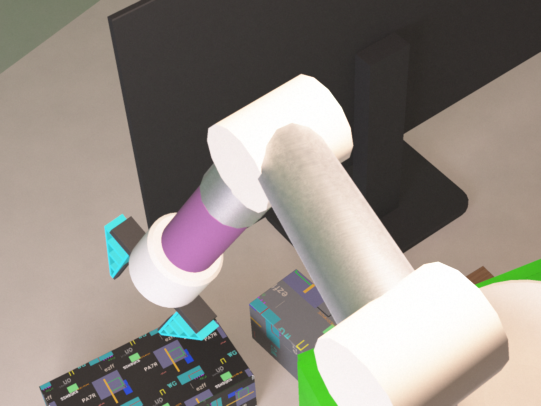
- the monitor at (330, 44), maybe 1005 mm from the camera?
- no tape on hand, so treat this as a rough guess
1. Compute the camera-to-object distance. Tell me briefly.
1177 mm, roughly.
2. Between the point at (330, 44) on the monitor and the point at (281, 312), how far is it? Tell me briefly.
299 mm
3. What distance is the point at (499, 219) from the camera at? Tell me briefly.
I'd estimate 1417 mm.
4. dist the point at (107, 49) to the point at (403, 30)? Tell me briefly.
The distance is about 560 mm.
